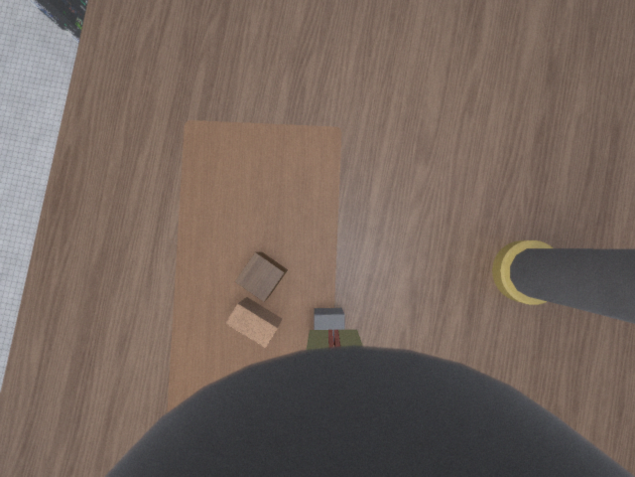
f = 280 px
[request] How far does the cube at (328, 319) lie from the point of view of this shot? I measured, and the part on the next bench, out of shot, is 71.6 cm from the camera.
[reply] 36.8 cm
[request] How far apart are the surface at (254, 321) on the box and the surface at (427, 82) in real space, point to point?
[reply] 42.2 cm
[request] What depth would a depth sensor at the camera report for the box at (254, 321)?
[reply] 35.8 cm
